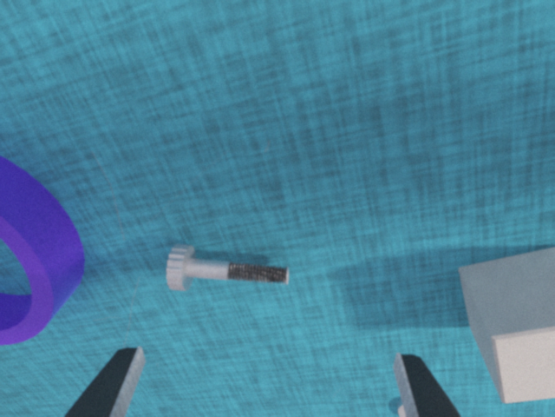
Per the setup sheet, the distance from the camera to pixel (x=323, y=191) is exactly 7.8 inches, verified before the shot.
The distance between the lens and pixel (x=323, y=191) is 7.8 inches.
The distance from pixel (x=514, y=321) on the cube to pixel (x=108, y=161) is 8.6 inches.
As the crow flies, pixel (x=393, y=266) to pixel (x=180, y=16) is 6.7 inches.
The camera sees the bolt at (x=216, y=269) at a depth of 8.3 inches.
